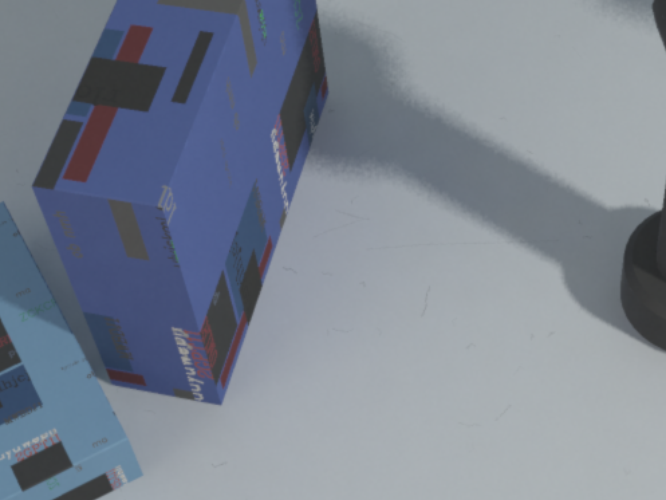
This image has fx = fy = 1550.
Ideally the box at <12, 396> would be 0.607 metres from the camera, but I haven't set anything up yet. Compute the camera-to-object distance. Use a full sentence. Relative to the camera, the box at <12, 396> sits at a depth of 0.746 metres.
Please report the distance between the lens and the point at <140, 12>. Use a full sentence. The z-distance from the camera to the point at <140, 12> is 0.708 metres.
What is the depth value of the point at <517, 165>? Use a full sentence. The point at <517, 165> sits 0.849 metres from the camera.
